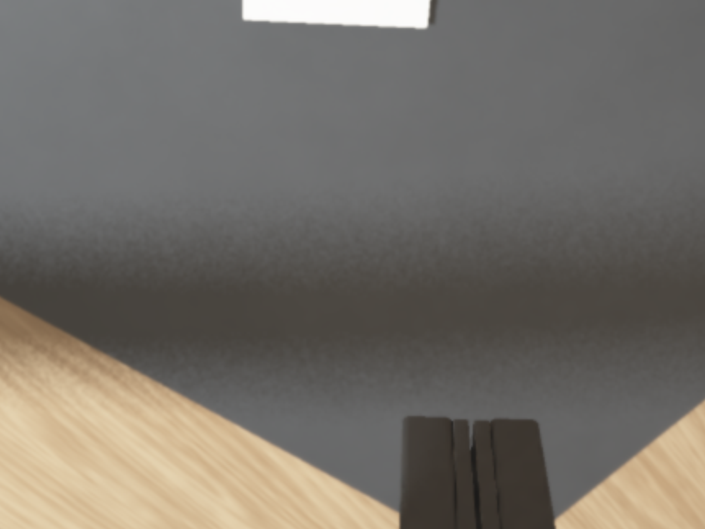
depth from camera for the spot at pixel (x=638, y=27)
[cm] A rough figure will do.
It's roughly 38 cm from the lens.
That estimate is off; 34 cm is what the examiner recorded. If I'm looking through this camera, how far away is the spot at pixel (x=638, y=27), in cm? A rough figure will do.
The stated value is 34 cm.
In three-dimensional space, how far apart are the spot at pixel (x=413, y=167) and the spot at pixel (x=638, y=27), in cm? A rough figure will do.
9 cm
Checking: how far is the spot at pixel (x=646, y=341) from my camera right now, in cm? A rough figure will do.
The depth is 42 cm.
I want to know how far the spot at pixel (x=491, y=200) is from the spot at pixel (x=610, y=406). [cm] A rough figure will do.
I get 12 cm.
